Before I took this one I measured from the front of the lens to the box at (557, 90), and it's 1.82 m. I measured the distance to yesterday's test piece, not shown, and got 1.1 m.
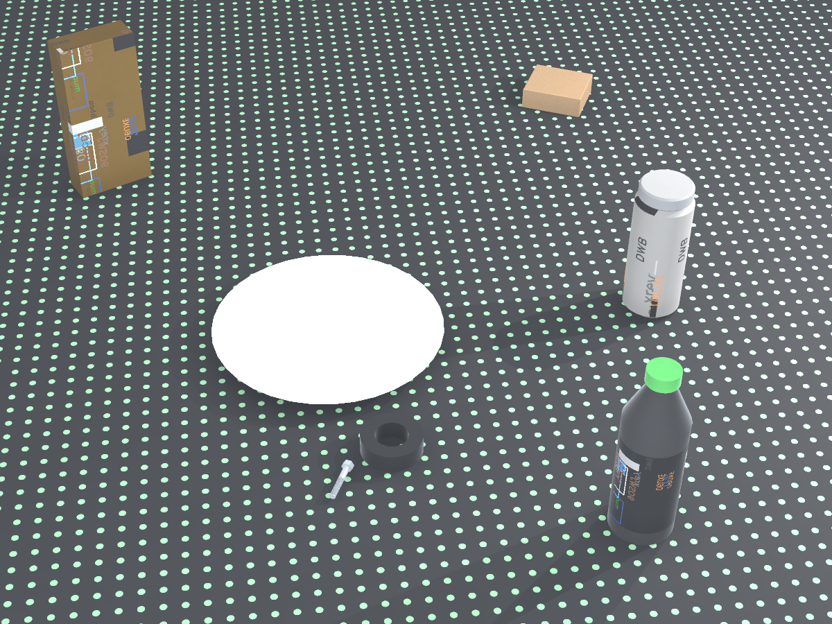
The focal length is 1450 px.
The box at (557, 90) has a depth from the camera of 1.82 m.
